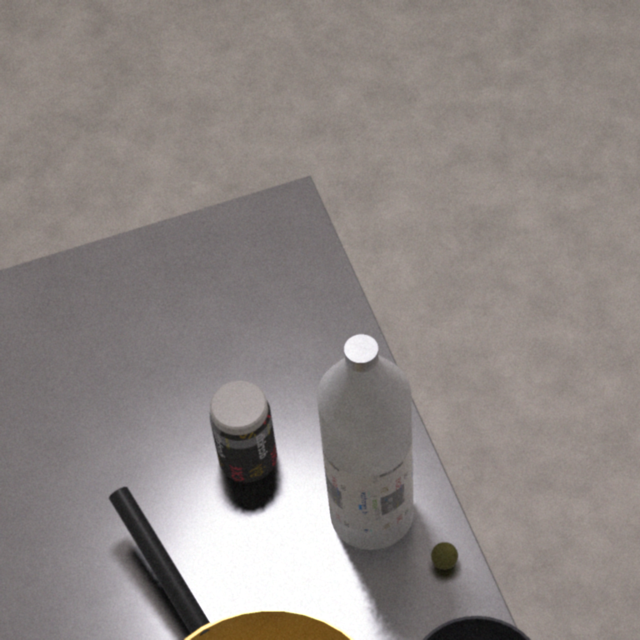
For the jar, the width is 0.2 feet.
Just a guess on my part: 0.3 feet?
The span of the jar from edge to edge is 0.2 feet.
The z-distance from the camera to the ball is 5.6 feet.
